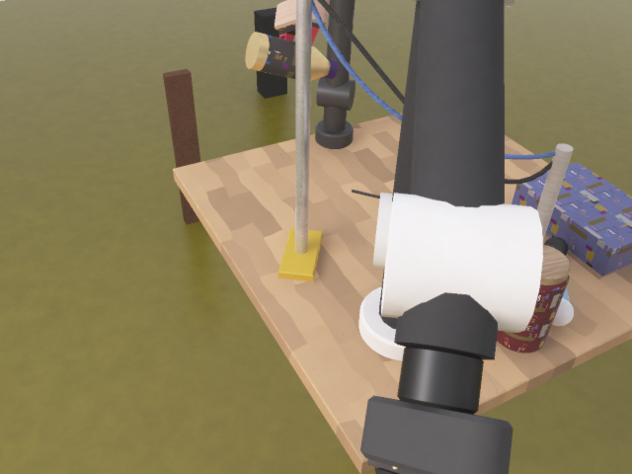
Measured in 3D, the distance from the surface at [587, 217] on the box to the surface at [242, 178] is 64.2 centimetres.
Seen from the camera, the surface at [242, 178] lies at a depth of 121.8 centimetres.
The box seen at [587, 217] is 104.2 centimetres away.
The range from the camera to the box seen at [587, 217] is 104.2 centimetres.
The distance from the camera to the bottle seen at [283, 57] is 89.7 centimetres.
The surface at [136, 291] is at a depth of 209.2 centimetres.
